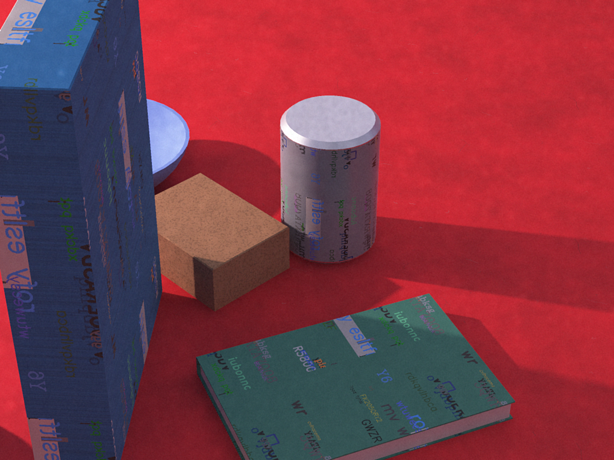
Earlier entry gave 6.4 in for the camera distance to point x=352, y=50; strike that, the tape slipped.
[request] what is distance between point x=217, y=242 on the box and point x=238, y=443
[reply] About 6.8 in apart.
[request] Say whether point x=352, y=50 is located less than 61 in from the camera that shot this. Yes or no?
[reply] yes
